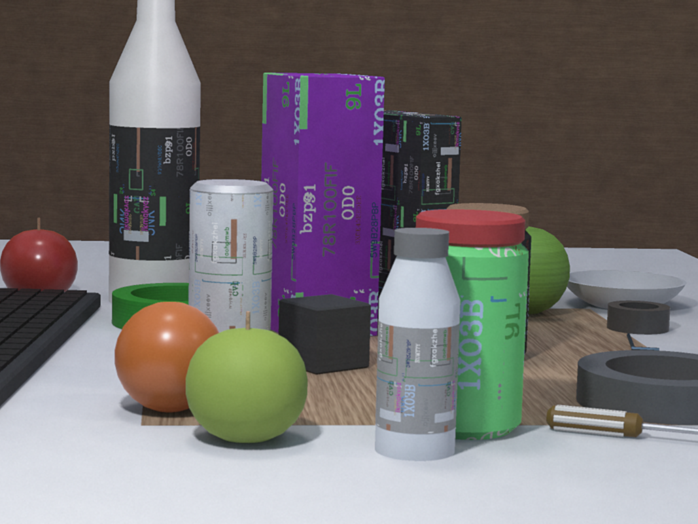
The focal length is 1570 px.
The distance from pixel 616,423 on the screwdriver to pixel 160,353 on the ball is 27 cm.
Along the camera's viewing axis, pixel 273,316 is 121.9 cm out.
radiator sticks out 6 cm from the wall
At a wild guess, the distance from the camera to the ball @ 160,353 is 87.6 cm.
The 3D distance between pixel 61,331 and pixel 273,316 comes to 17.1 cm.
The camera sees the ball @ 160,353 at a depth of 92.1 cm.
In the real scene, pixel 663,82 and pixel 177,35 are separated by 263 cm, point to point.
